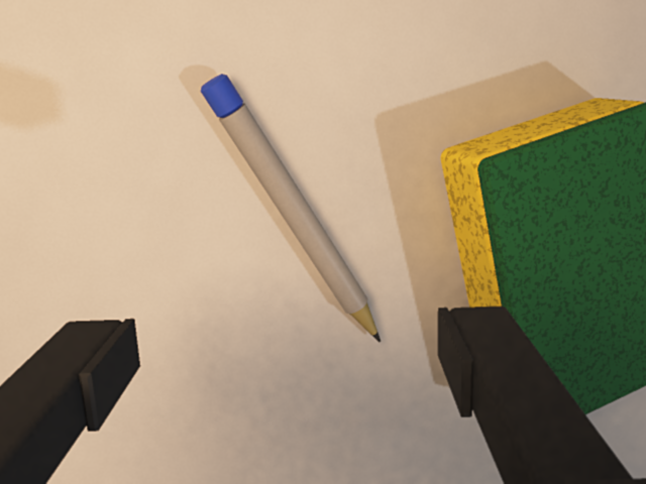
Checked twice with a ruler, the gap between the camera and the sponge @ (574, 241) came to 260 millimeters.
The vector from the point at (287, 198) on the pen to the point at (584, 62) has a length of 152 millimeters.
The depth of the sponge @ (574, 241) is 260 millimeters.
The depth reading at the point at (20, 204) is 231 millimeters.
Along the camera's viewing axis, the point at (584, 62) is 285 millimeters out.
